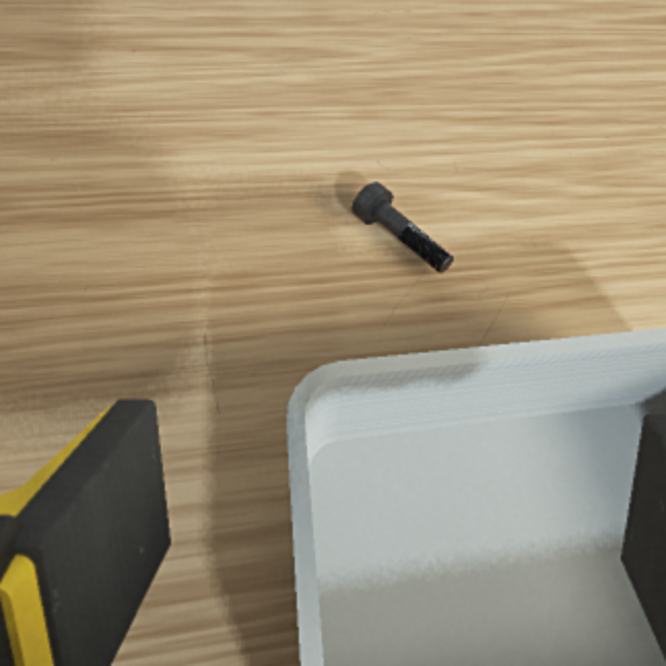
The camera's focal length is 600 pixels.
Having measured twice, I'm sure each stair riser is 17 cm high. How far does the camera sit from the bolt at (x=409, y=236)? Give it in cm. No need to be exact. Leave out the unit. 20
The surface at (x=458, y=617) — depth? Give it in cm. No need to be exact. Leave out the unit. 16
